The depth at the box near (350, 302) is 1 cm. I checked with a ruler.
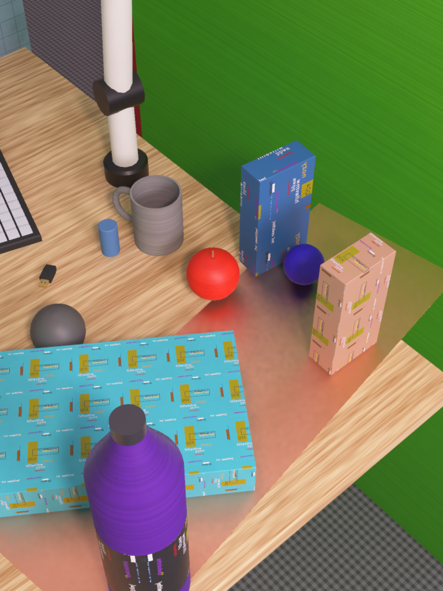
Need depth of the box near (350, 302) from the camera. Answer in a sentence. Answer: It looks closer to 1.037 m, so I'd double-check that 1 cm.
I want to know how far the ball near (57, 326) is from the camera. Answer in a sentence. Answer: It's roughly 1.098 m from the lens.
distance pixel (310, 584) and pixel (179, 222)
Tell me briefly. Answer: roughly 1.008 m
